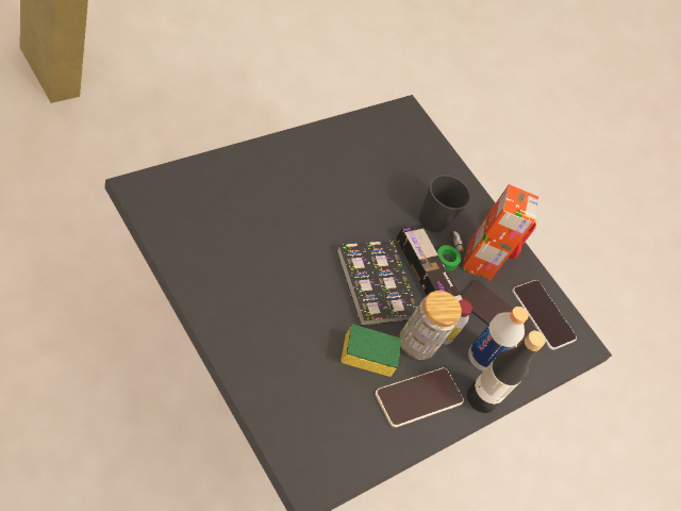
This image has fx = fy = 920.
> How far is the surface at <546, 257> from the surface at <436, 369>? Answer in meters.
1.27
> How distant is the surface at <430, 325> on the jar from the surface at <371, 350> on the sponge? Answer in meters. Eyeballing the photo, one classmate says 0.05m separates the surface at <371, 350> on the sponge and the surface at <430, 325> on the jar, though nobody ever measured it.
0.12
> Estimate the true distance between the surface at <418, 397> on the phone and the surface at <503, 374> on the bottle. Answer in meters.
0.17
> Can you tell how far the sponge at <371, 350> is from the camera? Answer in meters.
1.66
